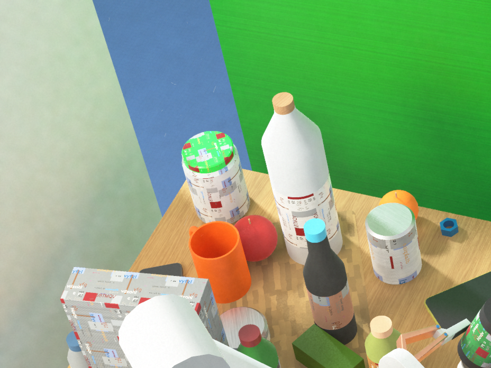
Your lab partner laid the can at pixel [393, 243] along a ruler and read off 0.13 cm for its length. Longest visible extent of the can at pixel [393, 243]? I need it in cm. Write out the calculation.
0.13 cm can't be right, so I'll go by the picture.
Distance: about 229.4 cm
Edge pixels: (387, 203), (399, 284)
Apparent size = sqrt((399 - 387)^2 + (284 - 203)^2) = 82 px
Focal length: about 1540 px
Physical size = distance * apparent size / focal length = 229.4 * 82 / 1540 = 12.2 cm
